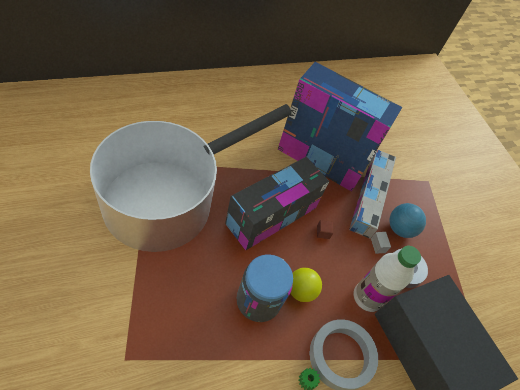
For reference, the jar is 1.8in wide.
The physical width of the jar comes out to 1.8in.
